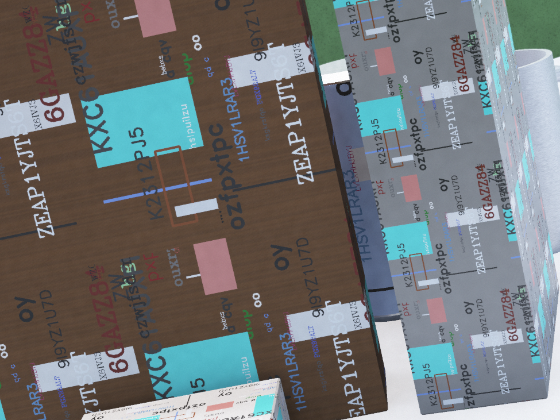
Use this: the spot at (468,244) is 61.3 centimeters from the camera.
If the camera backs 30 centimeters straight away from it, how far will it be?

91.3 centimeters.

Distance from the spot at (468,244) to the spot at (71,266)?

15.8 centimeters.

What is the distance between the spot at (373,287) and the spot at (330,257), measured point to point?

12.6 centimeters.

